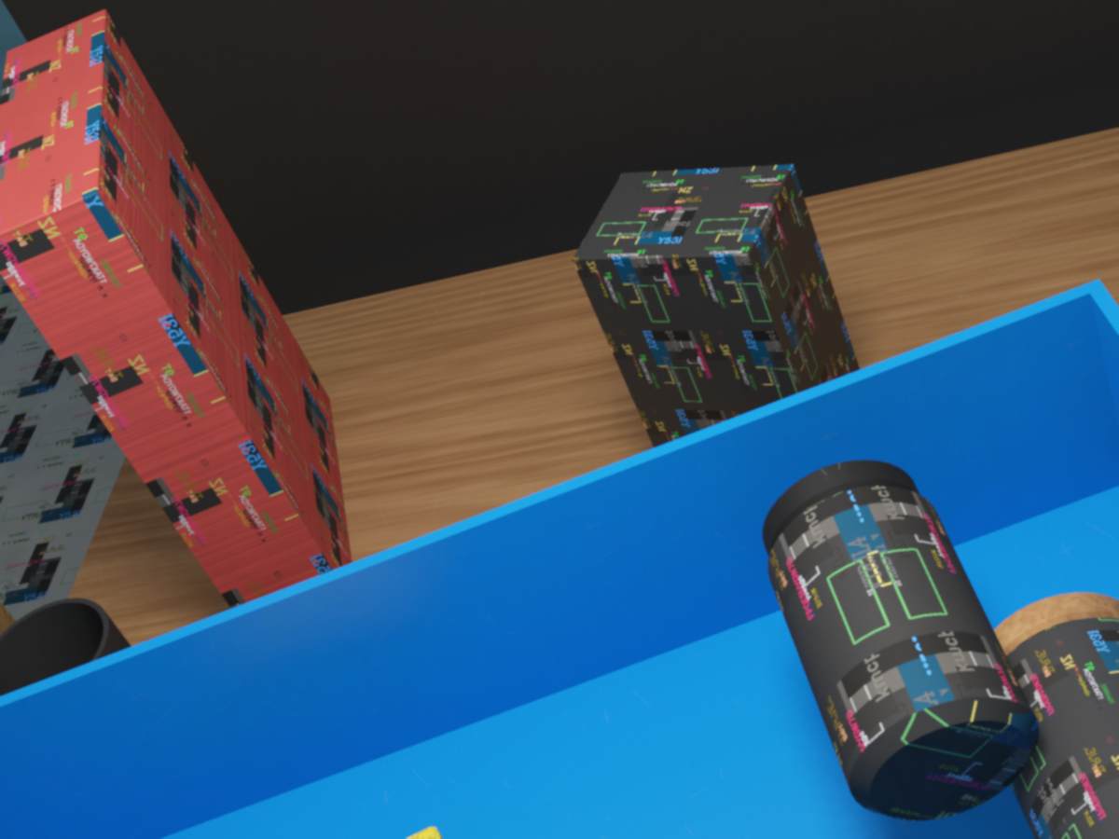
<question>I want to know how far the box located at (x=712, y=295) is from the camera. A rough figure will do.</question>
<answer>Roughly 85 centimetres.</answer>
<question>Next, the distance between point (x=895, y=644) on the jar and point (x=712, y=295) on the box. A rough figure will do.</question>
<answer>Roughly 23 centimetres.</answer>
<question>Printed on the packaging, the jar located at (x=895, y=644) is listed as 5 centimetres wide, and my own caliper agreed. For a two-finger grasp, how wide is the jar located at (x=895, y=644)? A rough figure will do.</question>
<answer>5 centimetres.</answer>
